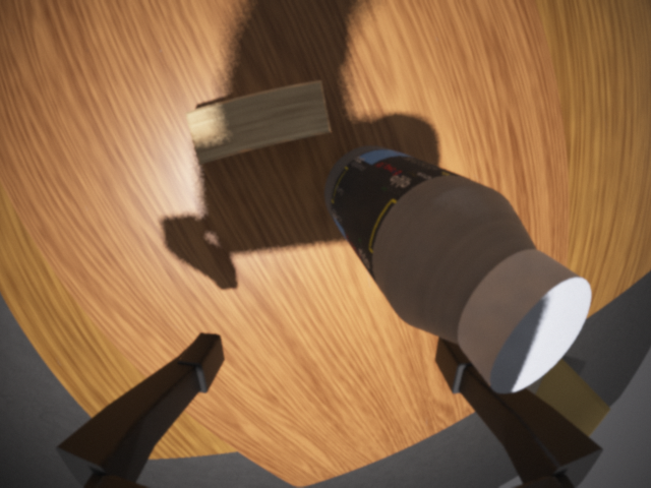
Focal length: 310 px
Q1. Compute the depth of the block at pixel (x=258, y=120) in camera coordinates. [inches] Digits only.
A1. 4.5

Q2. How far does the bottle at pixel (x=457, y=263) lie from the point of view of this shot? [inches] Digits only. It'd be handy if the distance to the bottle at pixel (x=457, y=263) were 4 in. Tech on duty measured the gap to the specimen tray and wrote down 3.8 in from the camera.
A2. 2.5

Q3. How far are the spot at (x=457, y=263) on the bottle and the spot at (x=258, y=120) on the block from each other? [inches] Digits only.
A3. 3.6

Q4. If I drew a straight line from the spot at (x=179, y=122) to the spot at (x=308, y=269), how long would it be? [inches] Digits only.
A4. 3.8

